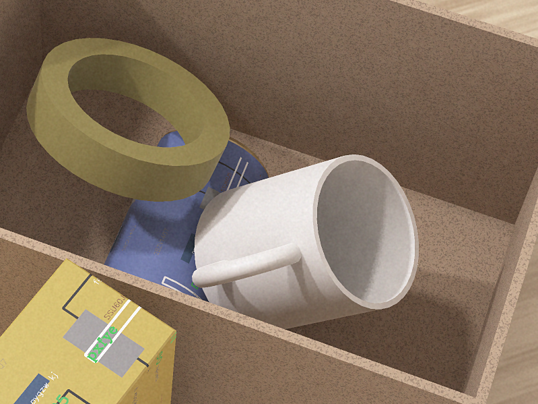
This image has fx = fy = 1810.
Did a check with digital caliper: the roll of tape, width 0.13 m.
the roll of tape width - 0.13 m
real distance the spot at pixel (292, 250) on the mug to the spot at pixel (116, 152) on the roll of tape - 0.127 m
